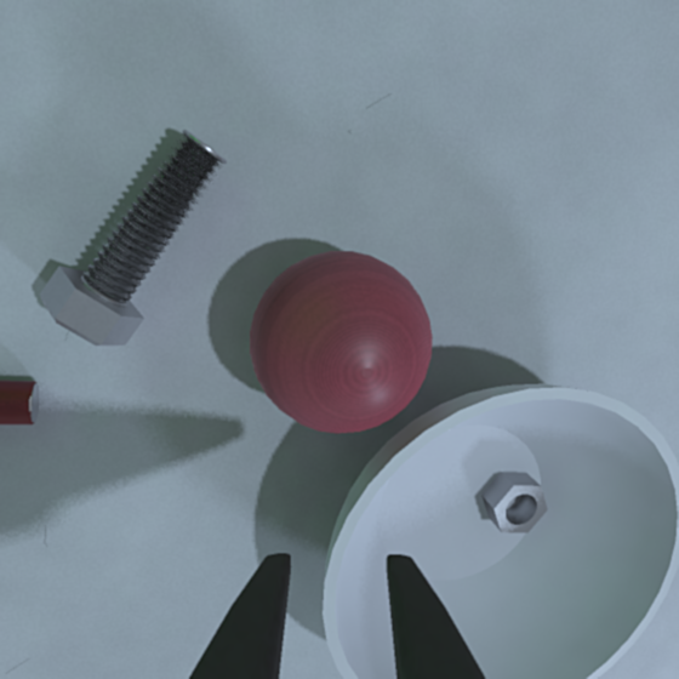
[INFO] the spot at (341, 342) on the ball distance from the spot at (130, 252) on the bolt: 5.1 centimeters
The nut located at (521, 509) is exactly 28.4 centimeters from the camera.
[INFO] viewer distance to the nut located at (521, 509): 28.4 centimeters
